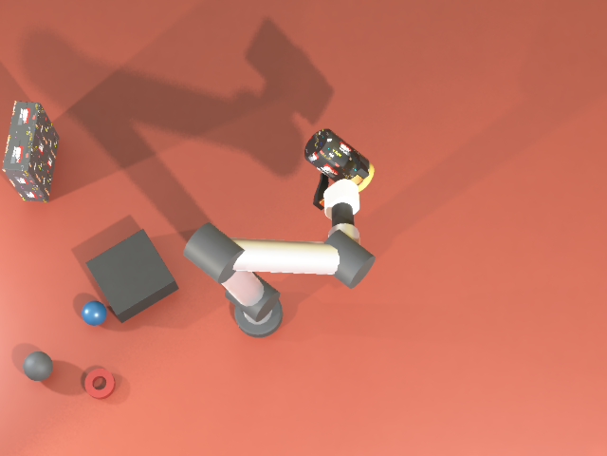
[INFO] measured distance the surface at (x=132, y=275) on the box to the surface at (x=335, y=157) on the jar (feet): 1.9
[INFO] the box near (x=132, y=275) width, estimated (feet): 0.5
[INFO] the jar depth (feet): 11
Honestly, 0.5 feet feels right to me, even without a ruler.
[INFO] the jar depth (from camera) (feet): 11
